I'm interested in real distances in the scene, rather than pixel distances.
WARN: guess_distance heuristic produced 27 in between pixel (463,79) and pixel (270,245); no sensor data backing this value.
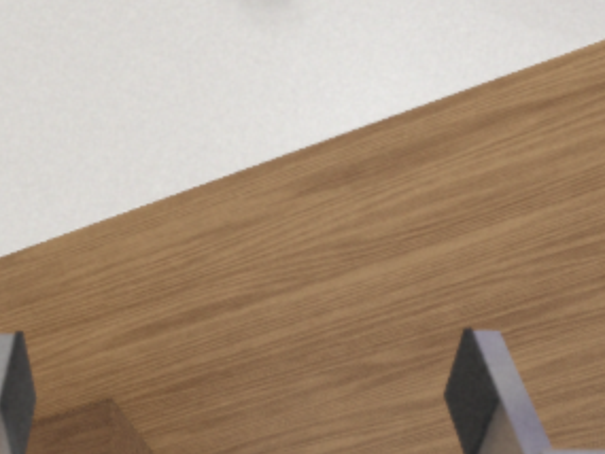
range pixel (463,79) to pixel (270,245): 34.5 in
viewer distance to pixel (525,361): 52 in
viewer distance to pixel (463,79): 7.8 in
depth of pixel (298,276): 44 in
